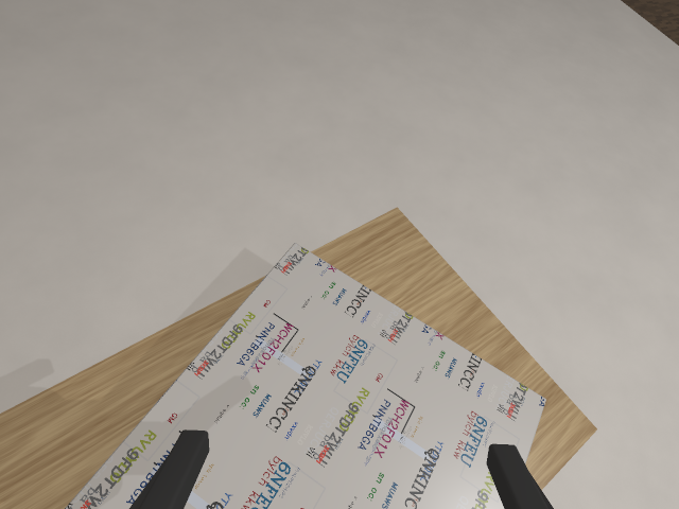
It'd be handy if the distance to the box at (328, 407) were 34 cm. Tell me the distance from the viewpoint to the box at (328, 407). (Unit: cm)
26.6 cm
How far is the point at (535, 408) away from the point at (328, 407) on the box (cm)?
13.7 cm
